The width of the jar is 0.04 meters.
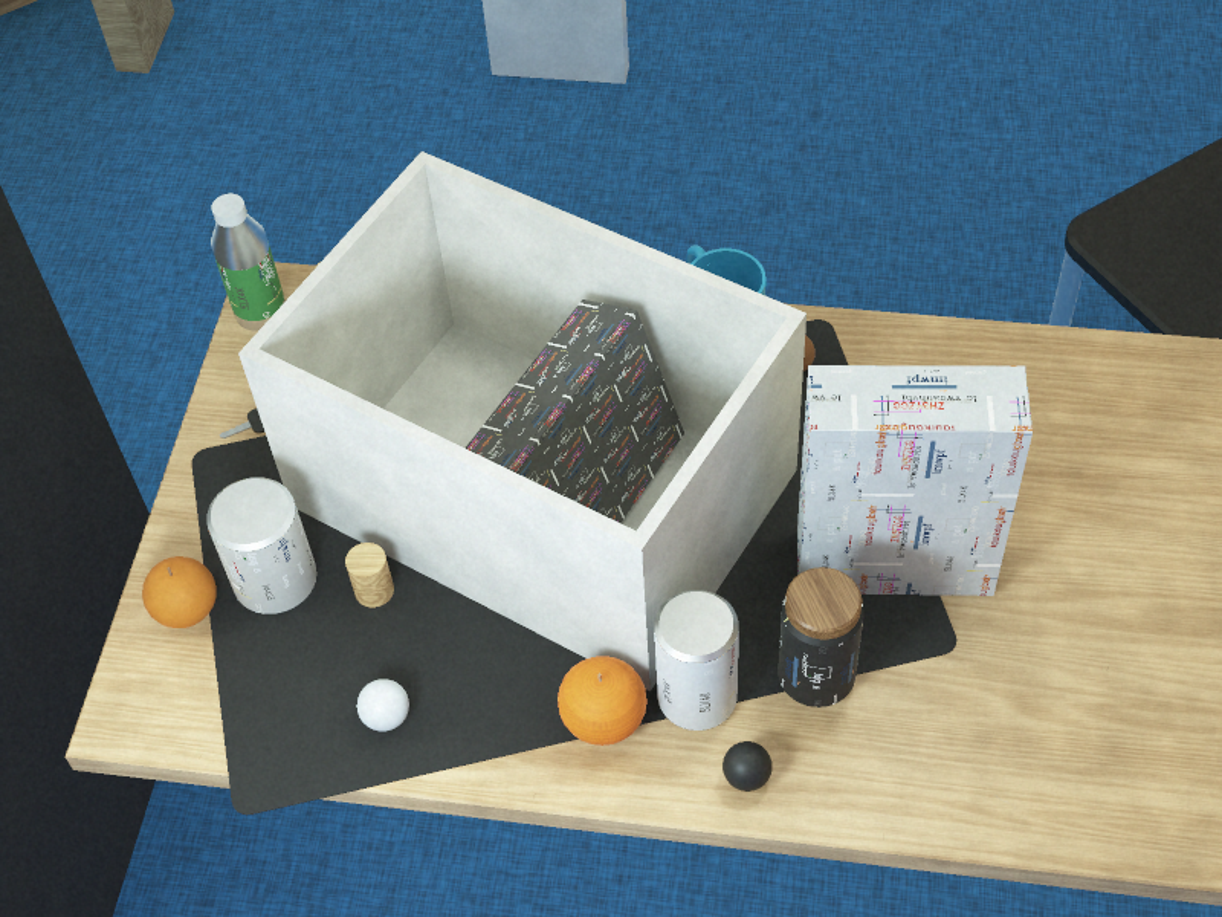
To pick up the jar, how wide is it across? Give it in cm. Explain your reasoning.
Physical span ≈ 4.0 cm (from the question)
There's nothing to calculate: the width is 4.0 cm.
